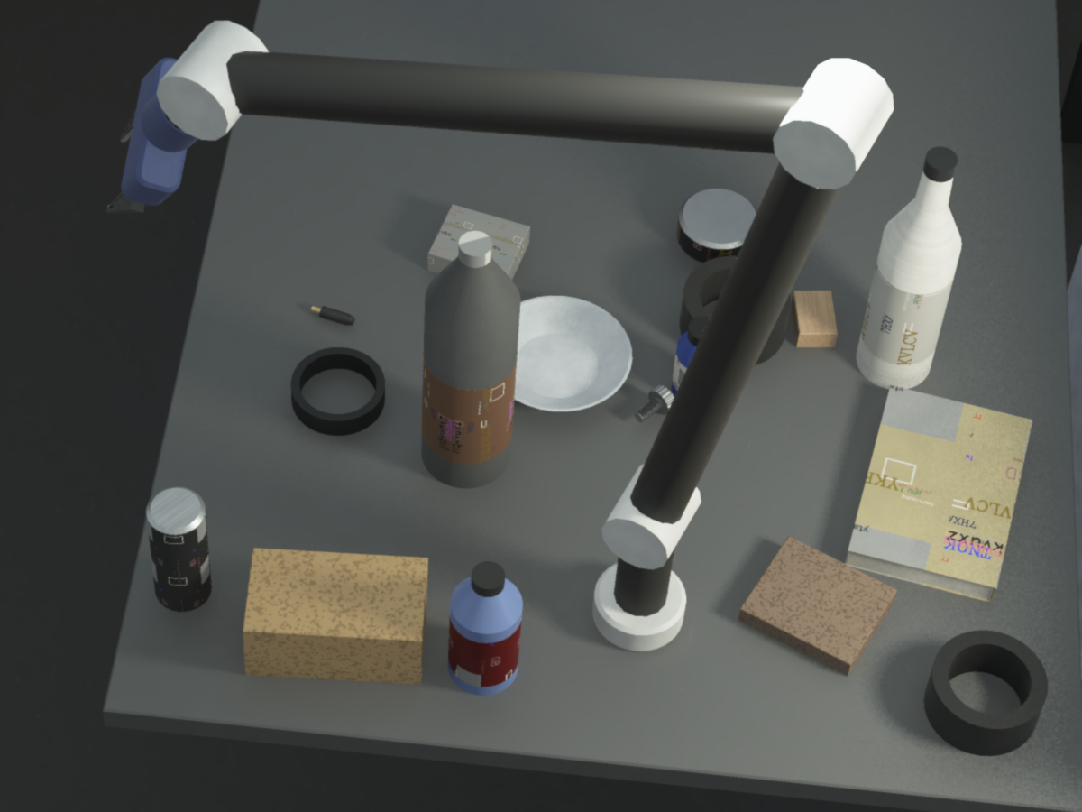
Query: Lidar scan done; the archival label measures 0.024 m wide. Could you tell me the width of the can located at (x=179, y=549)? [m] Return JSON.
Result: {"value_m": 0.05}
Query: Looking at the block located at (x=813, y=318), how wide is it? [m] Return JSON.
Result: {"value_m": 0.04}
